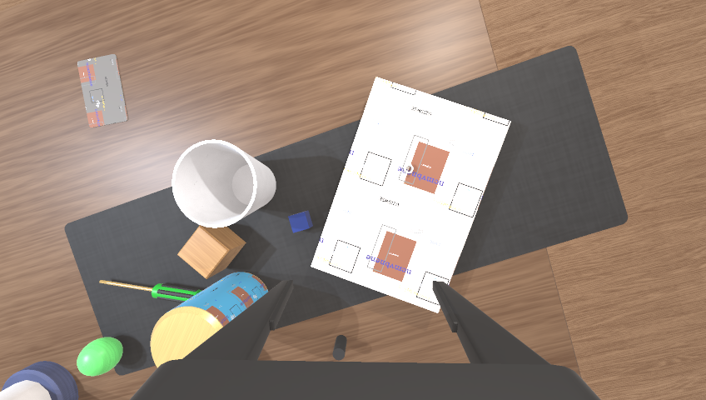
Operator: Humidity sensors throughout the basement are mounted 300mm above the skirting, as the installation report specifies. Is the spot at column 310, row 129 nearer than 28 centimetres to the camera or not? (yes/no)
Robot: no
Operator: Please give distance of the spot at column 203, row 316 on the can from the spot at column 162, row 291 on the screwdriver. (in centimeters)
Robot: approximately 14.3 centimetres
